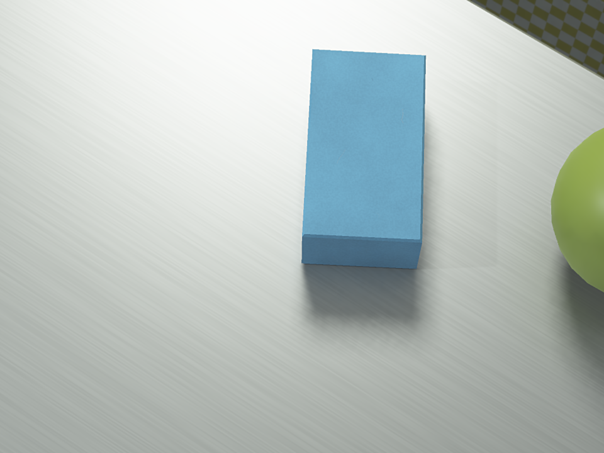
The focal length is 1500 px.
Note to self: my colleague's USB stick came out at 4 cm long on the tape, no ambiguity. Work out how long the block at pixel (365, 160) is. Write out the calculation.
Depth ~ 58.7 cm
Edges: (360, 265), (370, 52)
Apparent size = sqrt((370 - 360)**2 + (265 - 52)**2) = 213 px
Actual size = depth * apparent size / focal length = 58.7 * 213 / 1500 = 8.3 cm
